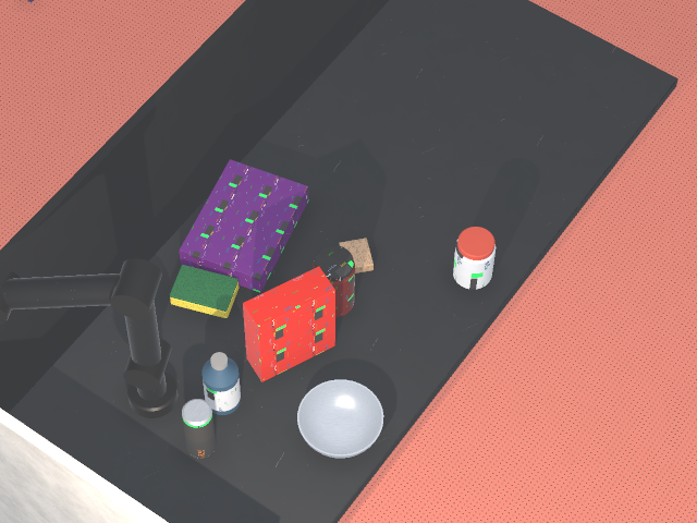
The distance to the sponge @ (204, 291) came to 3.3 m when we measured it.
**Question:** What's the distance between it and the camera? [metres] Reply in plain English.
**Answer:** I'll go with the given 3.3 m.

